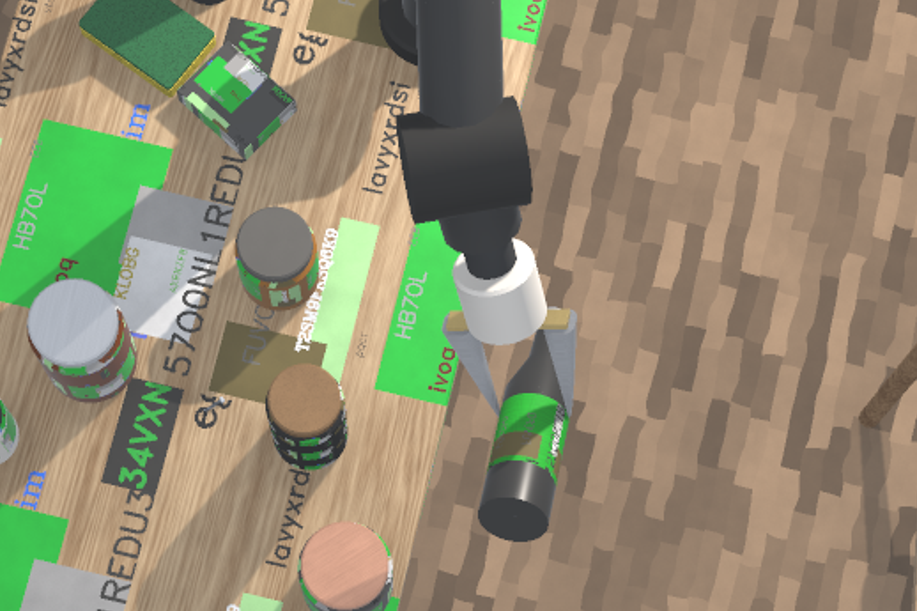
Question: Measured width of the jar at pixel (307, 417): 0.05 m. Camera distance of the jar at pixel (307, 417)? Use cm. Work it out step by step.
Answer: True span = 5.0 cm (as stated)
Opposite edges: (270, 426), (343, 407)
Span in pixels = √((343 − 270)² + (426 − 407)²) = 75 px
Focal length ≈ 2240 px
Depth = focal length × true span / span in pixels = 2240 × 5.0 / 75 = 149.3 cm
